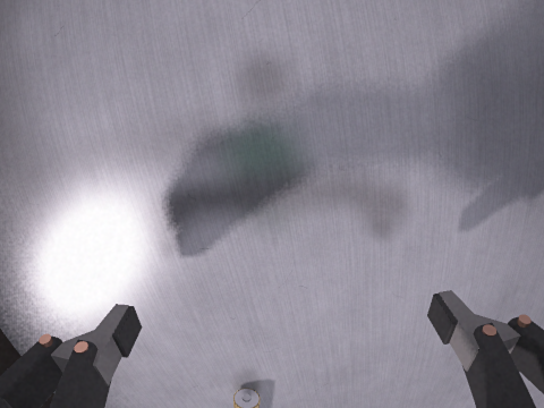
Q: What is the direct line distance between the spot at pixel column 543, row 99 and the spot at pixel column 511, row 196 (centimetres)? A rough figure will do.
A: 5cm
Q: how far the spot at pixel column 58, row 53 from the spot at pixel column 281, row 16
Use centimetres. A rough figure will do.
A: 8cm
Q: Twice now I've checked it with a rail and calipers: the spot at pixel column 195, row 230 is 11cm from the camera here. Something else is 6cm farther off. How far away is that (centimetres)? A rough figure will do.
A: 17cm
